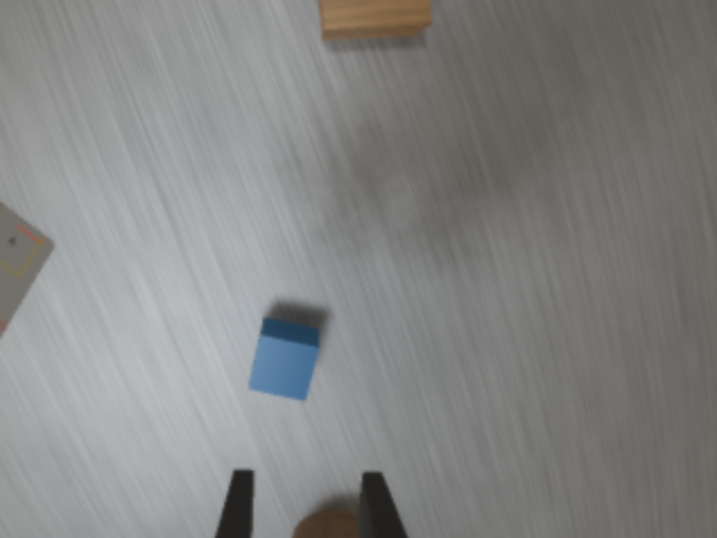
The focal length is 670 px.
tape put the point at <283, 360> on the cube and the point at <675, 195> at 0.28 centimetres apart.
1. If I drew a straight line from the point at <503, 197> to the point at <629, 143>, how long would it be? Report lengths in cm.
5.9 centimetres
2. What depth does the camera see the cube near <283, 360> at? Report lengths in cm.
24 centimetres
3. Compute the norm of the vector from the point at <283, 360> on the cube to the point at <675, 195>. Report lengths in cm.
It looks closer to 17.5 centimetres, so I'd double-check that 0.28 centimetres.
